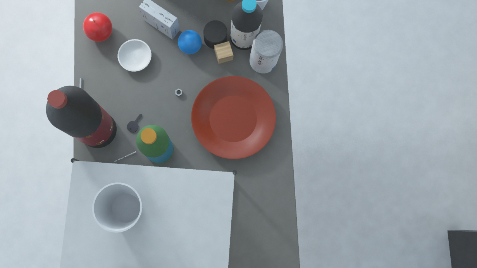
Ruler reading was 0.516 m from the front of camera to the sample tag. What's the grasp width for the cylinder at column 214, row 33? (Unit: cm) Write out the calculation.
Distance from the camera ≈ 115.5 cm
Endpoints: (203, 34), (226, 34)
Apparent size = 226 − 203 = 23 px
Focal length ≈ 490 px
Actual size = distance from the camera × apparent size / focal length = 115.5 × 23 / 490 = 5.4 cm
